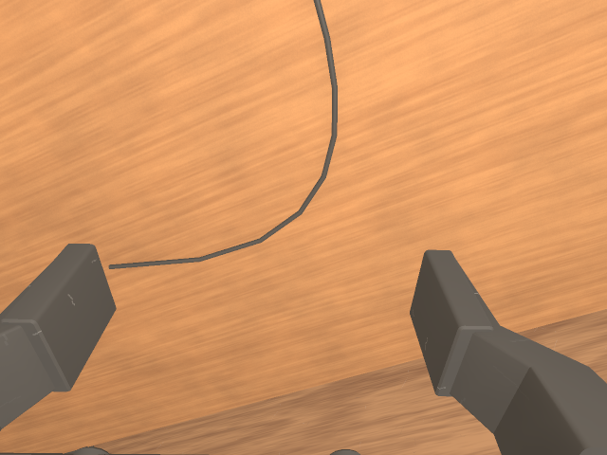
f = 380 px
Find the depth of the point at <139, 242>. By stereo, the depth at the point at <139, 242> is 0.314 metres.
0.314 metres

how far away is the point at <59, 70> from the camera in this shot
0.24 metres

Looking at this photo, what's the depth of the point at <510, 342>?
0.081 metres

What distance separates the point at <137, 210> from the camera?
0.297 metres

